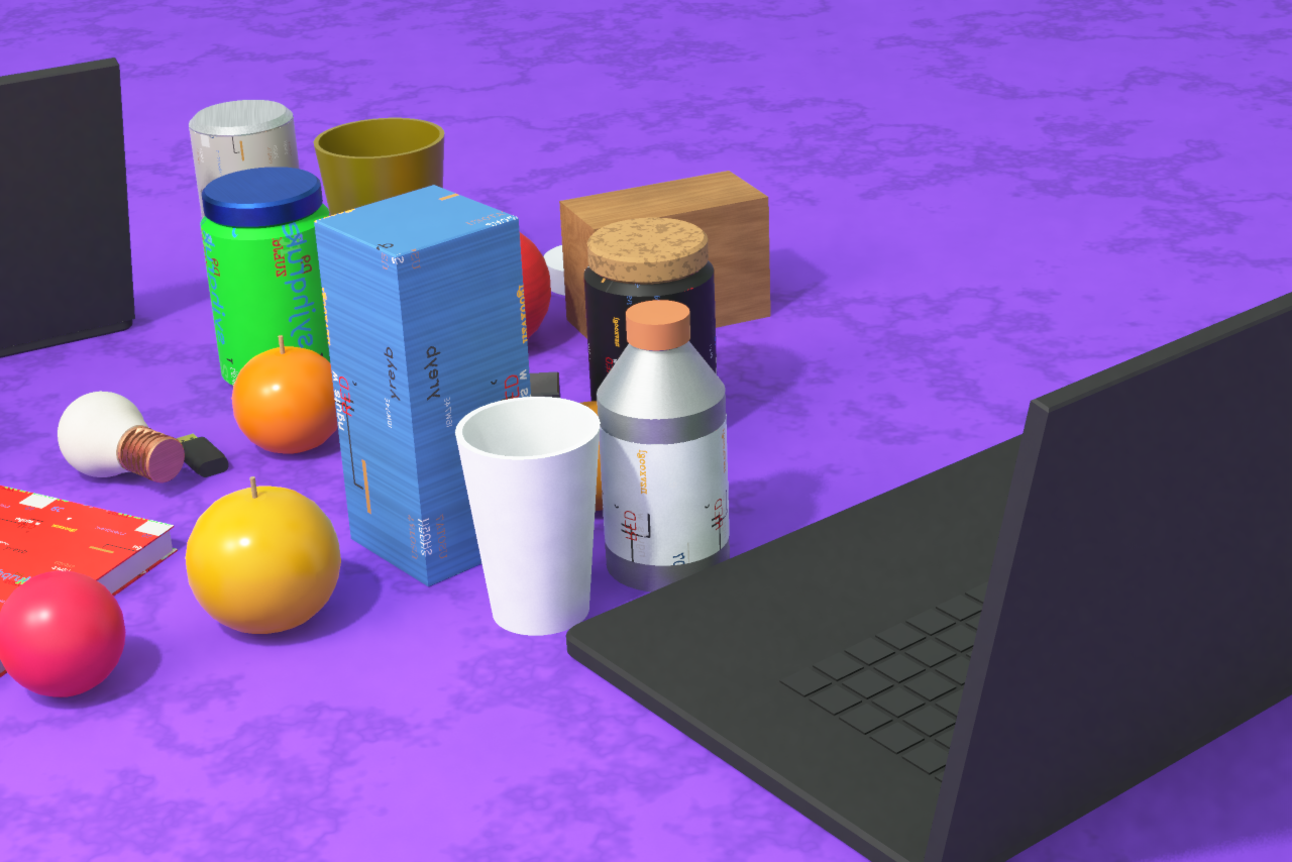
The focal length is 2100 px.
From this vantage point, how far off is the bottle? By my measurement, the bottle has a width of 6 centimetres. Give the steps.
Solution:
Actual span = 6.0 cm (given)
Opposite edges: (600, 448), (726, 441)
Apparent span = √((726 − 600)² + (448 − 441)²) = 126 px
Depth = focal length × actual span ÷ apparent span = 2100 × 6.0 ÷ 126 = 100.0 cm
